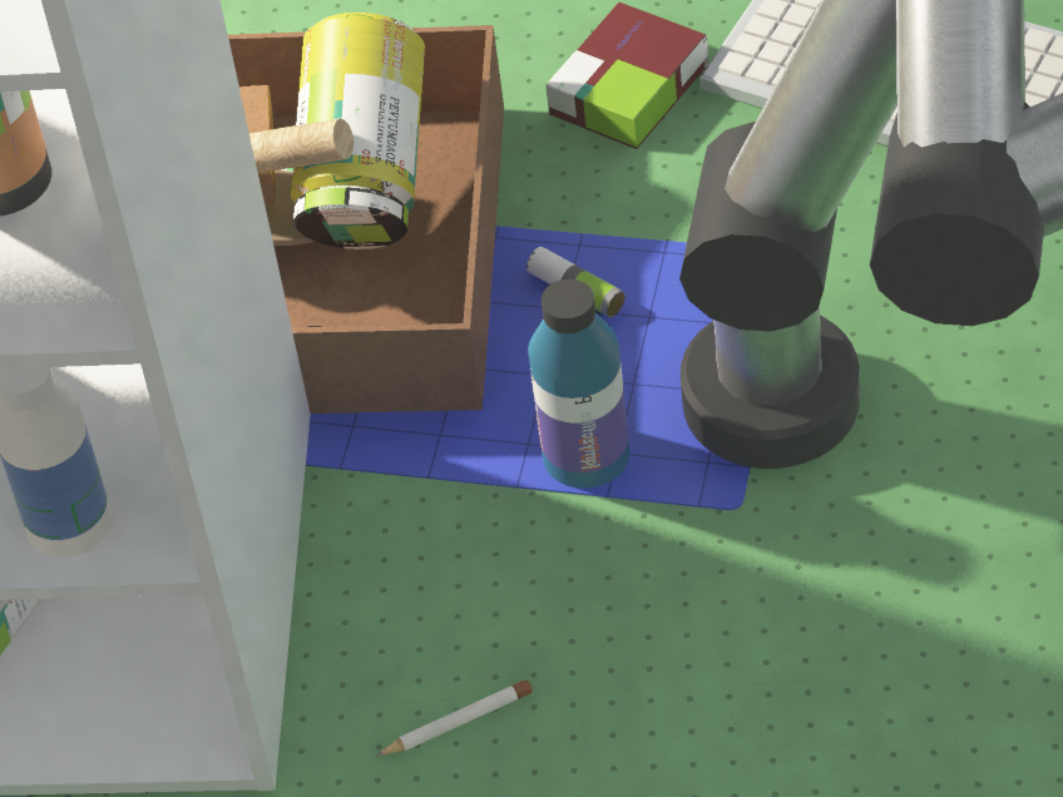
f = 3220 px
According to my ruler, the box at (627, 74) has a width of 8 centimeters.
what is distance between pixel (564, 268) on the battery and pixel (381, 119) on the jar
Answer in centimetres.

13 centimeters

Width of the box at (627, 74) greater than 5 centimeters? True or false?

true

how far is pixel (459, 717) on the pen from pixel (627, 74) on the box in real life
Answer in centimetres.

42 centimeters

